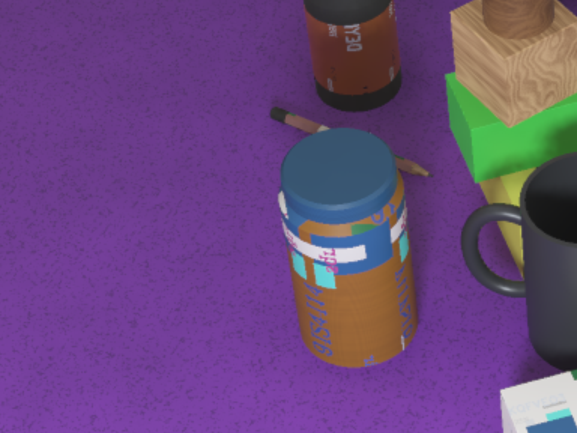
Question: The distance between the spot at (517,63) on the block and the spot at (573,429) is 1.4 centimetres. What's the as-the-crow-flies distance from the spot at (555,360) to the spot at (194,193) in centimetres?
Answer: about 27 centimetres

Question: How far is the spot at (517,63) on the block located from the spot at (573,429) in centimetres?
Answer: Roughly 21 centimetres. The 1.4 centimetres figure must have the wrong number or unit.

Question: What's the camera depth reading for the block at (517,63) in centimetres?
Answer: about 143 centimetres

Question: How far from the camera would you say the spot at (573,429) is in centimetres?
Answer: about 137 centimetres

